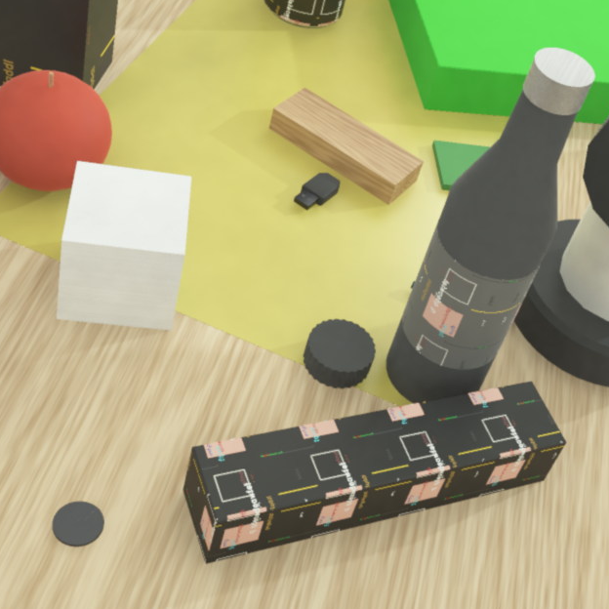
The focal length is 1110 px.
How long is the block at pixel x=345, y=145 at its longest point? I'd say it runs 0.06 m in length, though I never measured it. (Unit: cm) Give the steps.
Distance: about 78.0 cm
Edge pixels: (279, 104), (410, 185)
Span in pixels = sqrt((410 - 279)^2 + (185 - 104)^2) = 154 px
True span = distance * span in pixels / focal length = 78.0 * 154 / 1110 = 10.8 cm
